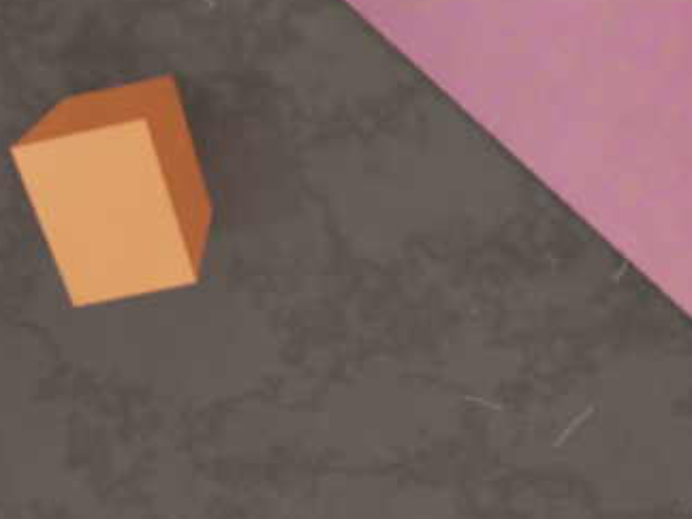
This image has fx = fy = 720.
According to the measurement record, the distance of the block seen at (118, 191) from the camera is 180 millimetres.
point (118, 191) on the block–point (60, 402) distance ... 124 millimetres
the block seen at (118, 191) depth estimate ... 180 millimetres
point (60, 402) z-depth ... 268 millimetres
